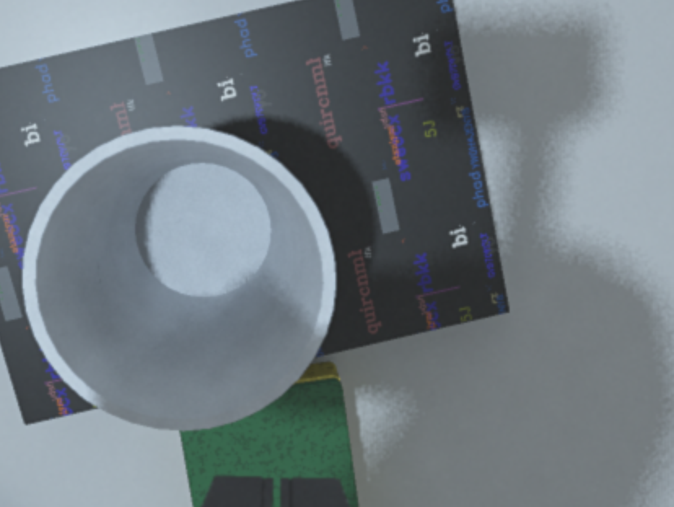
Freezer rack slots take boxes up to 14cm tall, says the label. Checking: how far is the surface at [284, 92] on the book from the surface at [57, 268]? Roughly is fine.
roughly 11cm

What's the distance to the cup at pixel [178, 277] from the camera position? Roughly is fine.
It's roughly 27cm from the lens.

